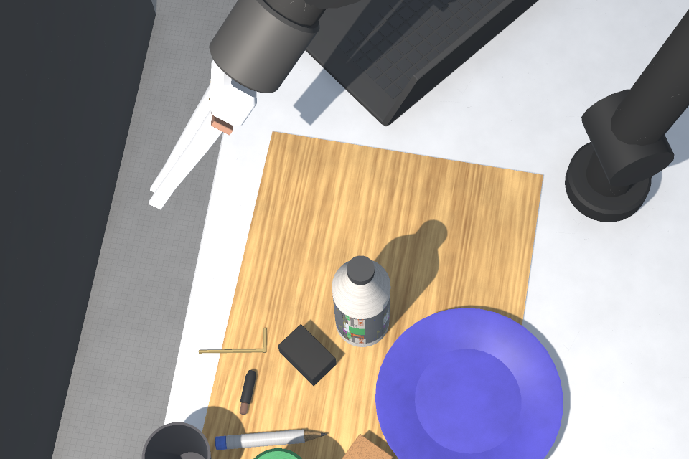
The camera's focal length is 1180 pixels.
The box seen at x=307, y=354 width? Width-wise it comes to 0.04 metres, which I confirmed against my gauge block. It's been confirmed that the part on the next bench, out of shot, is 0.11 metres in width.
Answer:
The span of the box seen at x=307, y=354 from edge to edge is 0.04 metres.
